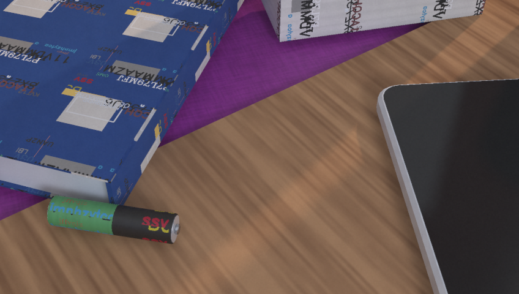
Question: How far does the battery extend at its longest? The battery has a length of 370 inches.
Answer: Roughly 1.8 inches. The 370 inches figure must have the wrong number or unit.

